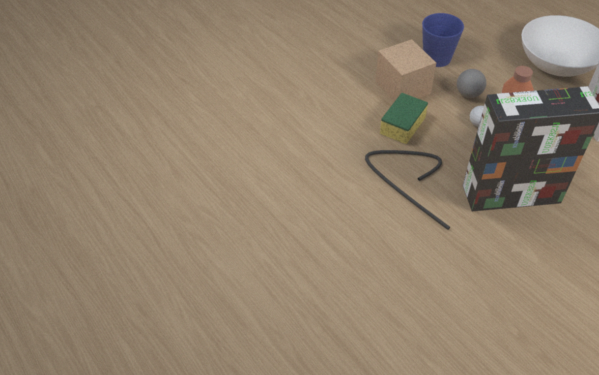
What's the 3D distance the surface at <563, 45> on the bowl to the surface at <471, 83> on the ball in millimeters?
285
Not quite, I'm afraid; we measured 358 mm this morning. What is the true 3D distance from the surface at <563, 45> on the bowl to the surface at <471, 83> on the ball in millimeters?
358
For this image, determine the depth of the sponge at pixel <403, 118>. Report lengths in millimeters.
1473
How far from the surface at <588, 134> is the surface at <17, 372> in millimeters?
1141
